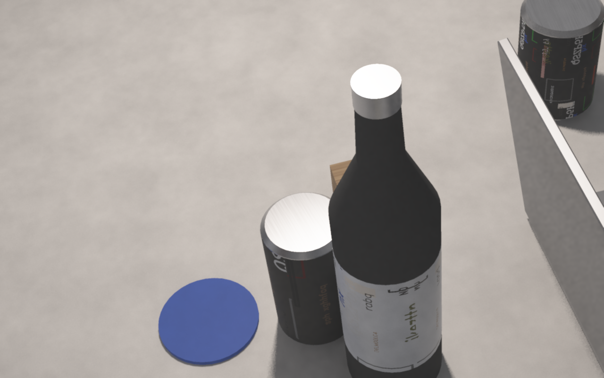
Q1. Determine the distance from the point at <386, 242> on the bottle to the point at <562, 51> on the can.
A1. Approximately 347 millimetres.

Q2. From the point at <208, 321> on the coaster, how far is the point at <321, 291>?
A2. Approximately 127 millimetres.

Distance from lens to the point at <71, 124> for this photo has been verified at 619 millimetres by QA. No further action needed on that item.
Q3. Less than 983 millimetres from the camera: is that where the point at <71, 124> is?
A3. Yes.

